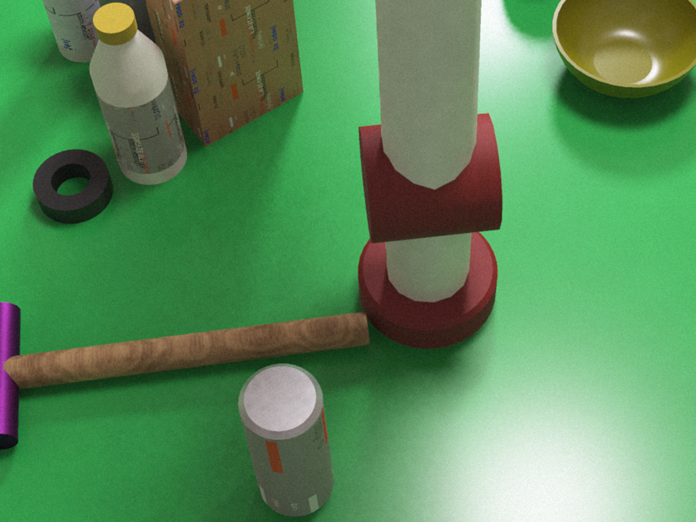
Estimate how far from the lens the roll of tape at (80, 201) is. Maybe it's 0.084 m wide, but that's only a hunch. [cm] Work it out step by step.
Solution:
True size ≈ 6.1 cm
Edge pixels: (37, 200), (108, 172)
Size in pixels = √((108 - 37)² + (200 - 172)²) = 76 px
Focal length ≈ 1290 px
Distance = focal length · true size / size in pixels = 1290 · 6.1 / 76 = 103.5 cm
